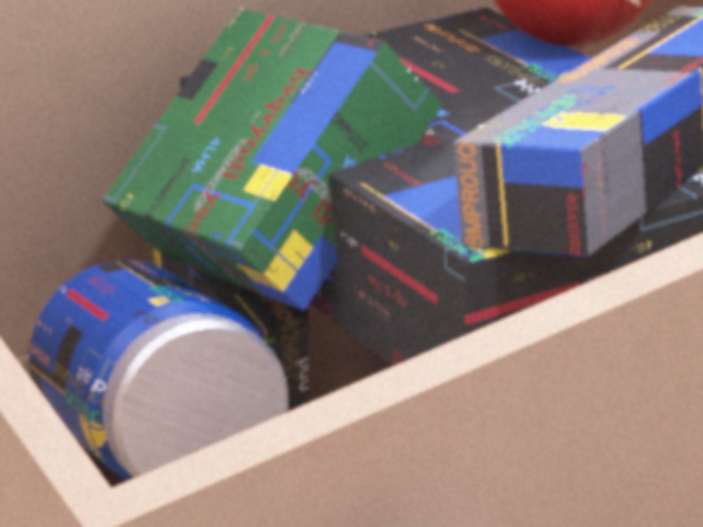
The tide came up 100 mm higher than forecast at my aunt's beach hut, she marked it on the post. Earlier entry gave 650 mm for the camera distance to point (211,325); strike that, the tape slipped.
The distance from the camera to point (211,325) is 884 mm.
